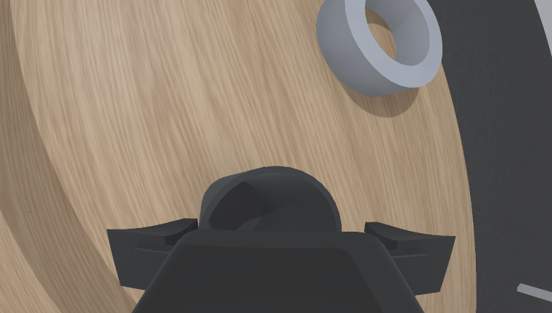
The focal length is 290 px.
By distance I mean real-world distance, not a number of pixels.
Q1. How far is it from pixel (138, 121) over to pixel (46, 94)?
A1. 80mm

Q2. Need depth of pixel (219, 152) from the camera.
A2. 216mm

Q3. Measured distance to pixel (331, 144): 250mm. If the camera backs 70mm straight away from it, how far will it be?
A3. 320mm

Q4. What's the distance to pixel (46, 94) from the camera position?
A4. 171mm

